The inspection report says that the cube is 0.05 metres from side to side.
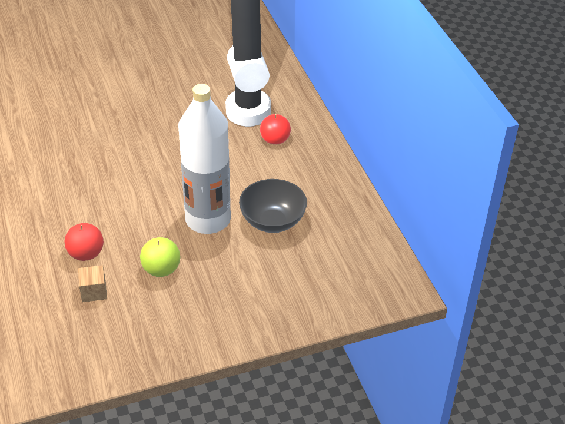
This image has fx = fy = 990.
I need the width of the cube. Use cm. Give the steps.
Actual size ≈ 5.0 cm (as stated)
So the width is 5.0 cm.
